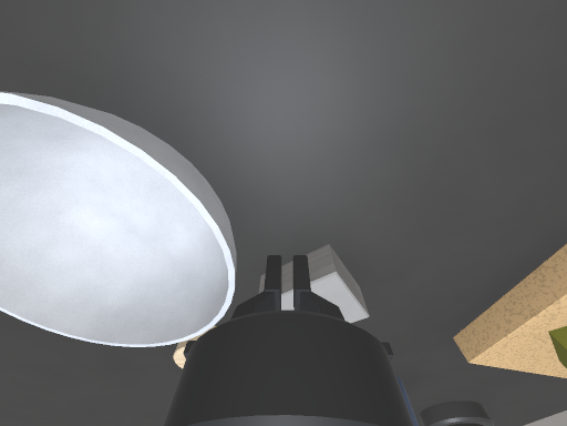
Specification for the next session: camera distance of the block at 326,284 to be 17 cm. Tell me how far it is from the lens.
14.3 cm
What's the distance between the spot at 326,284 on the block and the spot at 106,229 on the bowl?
15.3 cm
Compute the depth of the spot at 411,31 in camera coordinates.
9.8 cm
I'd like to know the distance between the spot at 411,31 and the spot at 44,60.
17.1 cm
